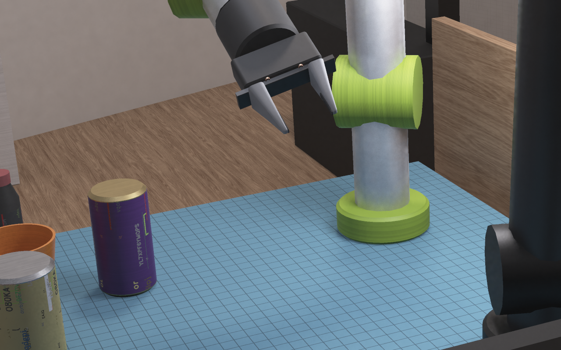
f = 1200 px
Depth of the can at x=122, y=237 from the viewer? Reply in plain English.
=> In camera coordinates, the can at x=122, y=237 has a depth of 133 cm.
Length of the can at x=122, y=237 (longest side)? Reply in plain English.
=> Along its longest axis, the can at x=122, y=237 measures 13 cm.
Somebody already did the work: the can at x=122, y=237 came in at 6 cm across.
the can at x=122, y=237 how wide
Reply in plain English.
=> The width across the can at x=122, y=237 works out to 6 cm.
